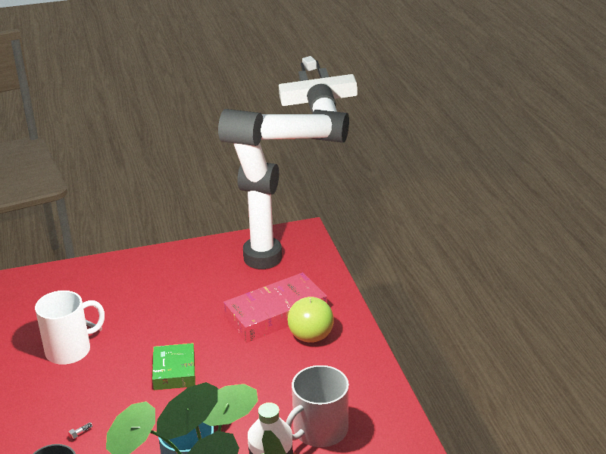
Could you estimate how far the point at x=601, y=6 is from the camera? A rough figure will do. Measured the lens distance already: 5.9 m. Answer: 5.9 m
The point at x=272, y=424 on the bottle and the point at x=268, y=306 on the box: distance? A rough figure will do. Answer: 0.5 m
